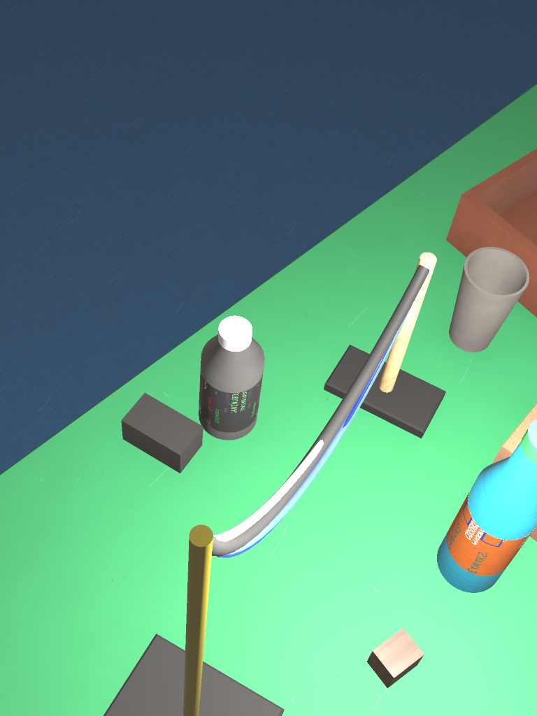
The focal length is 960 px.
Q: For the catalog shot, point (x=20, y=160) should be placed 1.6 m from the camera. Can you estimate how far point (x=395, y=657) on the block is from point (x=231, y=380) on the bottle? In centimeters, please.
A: About 27.6 cm
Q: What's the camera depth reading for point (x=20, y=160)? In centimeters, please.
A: About 199.7 cm
